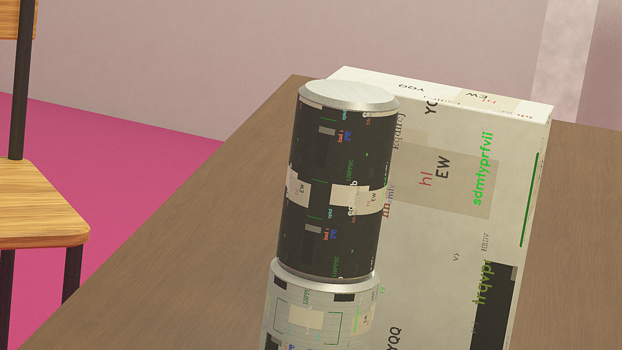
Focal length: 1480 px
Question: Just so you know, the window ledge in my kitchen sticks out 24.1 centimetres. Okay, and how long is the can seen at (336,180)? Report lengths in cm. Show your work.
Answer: Distance from the camera ≈ 96.2 cm
Endpoints: (322, 281), (351, 81)
Span in pixels = sqrt((351 - 322)^2 + (281 - 81)^2) = 202 px
Real span = distance from the camera * span in pixels / focal length = 96.2 * 202 / 1480 = 13.1 cm
